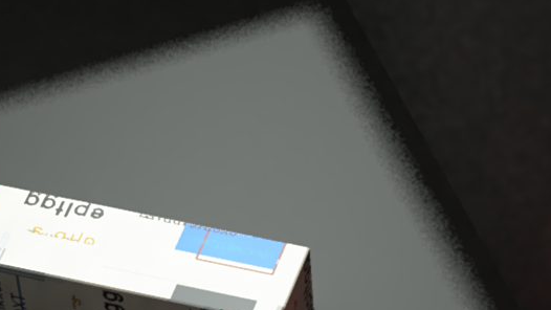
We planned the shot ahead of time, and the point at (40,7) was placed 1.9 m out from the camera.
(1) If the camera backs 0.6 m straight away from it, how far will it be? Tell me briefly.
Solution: That would be 2.5 m.
